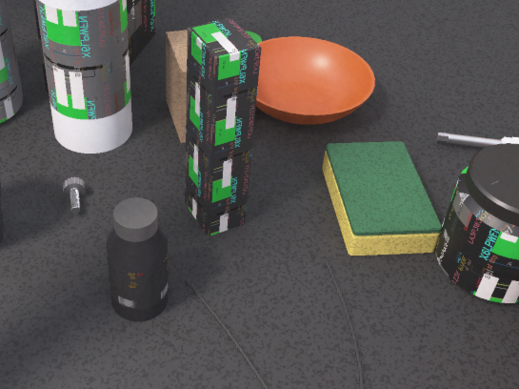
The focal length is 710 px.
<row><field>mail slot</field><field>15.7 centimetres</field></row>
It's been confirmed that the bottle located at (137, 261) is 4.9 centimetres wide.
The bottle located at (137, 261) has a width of 4.9 centimetres.
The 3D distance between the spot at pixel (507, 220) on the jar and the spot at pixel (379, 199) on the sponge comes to 13.6 centimetres.
